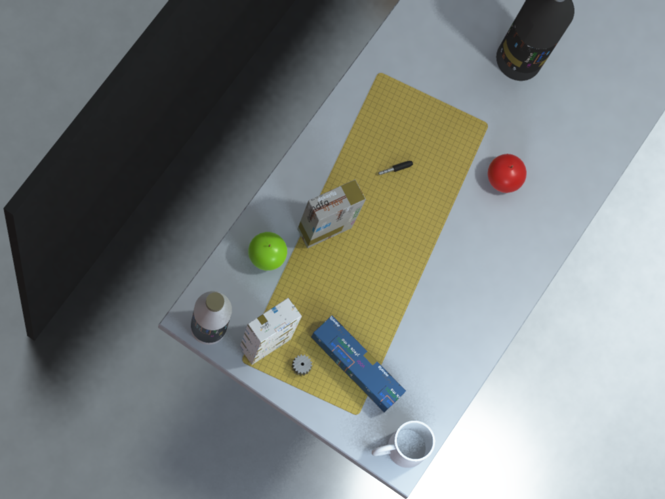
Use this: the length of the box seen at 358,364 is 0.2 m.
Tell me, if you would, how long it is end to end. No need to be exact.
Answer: 0.2 m
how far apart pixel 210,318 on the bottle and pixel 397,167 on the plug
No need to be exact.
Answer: 0.5 m
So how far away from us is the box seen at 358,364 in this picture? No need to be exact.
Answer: 3.3 m
